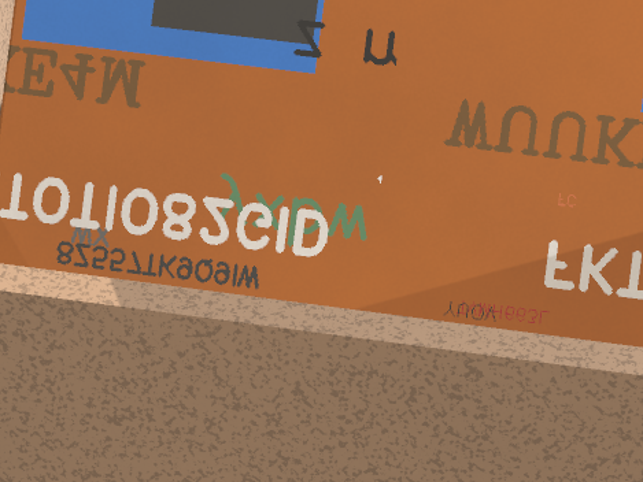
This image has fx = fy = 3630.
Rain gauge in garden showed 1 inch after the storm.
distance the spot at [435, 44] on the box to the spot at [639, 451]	5.4 inches.
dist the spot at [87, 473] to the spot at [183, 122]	4.2 inches.
